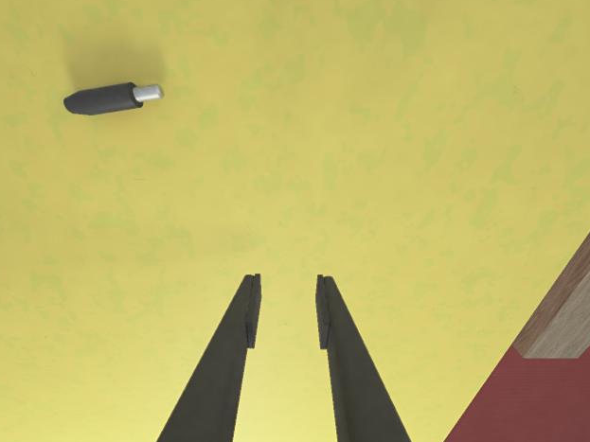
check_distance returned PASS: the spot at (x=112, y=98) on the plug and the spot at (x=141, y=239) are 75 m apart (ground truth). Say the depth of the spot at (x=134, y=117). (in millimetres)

around 113 millimeters

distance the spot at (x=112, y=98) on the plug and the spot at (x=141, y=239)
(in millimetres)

That 75 m doesn't fit this picture. I'd estimate 75 millimeters.

